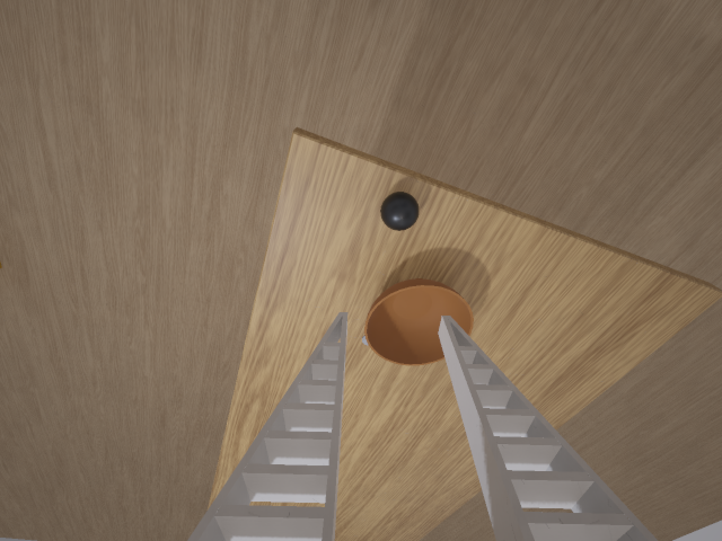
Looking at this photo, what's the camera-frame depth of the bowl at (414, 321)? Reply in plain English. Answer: Maybe 45.5 cm.
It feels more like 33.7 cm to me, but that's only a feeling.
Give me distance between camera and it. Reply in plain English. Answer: I'd say 45.5 cm.
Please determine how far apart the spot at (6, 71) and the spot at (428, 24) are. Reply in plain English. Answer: About 131.2 cm.
